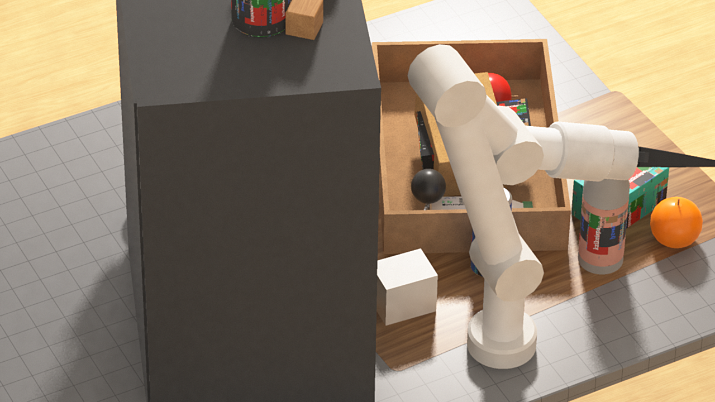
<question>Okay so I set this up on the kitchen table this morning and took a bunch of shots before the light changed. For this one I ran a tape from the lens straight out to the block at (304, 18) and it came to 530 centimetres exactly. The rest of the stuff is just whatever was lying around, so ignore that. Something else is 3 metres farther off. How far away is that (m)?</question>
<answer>8.3 metres</answer>
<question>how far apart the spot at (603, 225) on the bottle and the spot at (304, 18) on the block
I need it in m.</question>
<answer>0.89 metres</answer>
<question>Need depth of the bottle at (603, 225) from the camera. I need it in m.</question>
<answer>5.92 metres</answer>
